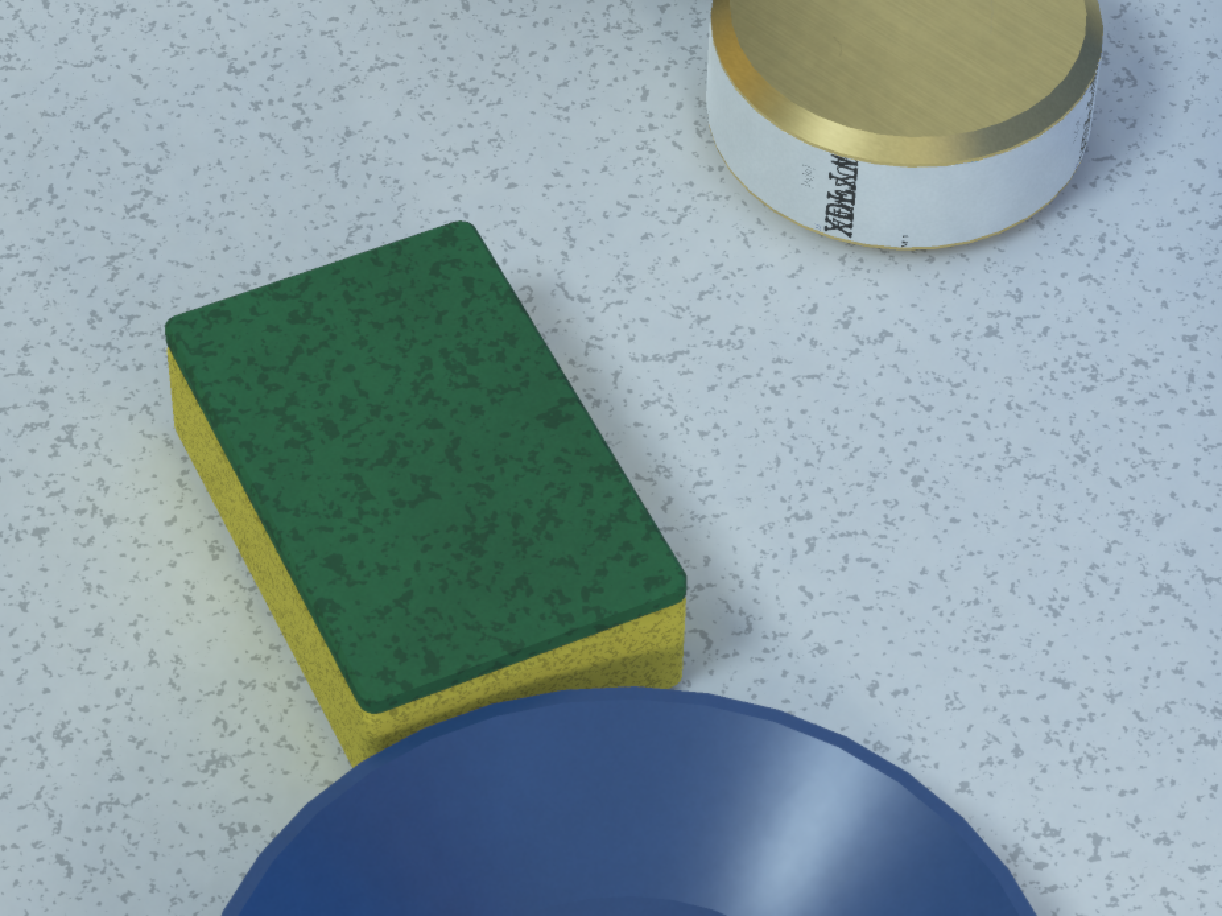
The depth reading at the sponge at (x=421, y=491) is 32.3 inches.
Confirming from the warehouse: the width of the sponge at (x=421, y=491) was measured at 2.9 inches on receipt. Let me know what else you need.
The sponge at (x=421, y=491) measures 2.9 inches across.
